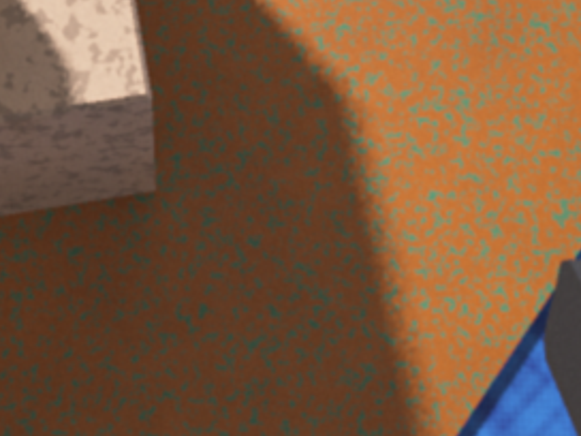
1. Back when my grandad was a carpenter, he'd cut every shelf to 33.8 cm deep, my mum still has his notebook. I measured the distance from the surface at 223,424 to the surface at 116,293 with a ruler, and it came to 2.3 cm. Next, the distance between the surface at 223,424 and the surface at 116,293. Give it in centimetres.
2.3 cm
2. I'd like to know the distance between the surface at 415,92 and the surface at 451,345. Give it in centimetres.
3.7 cm
